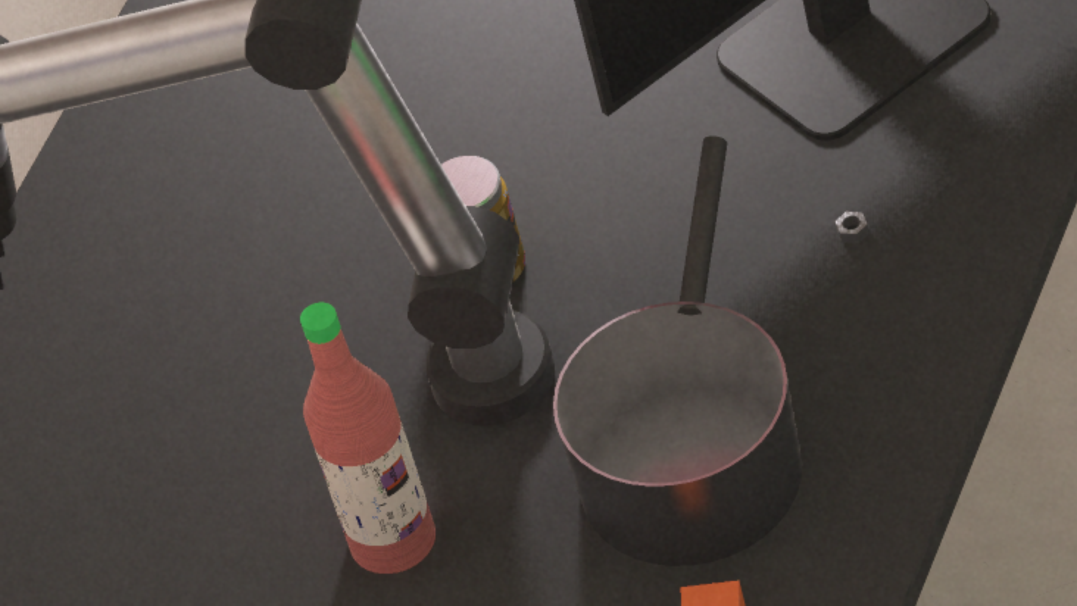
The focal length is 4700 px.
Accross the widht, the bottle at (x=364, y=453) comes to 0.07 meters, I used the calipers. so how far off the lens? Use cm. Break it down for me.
Actual size = 7.0 cm (as stated)
Edges: (316, 451), (400, 423)
Size in the image = √((400 − 316)² + (451 − 423)²) = 89 px
Distance from the camera = focal length × actual size / size in the image = 4700 × 7.0 / 89 = 369.7 cm
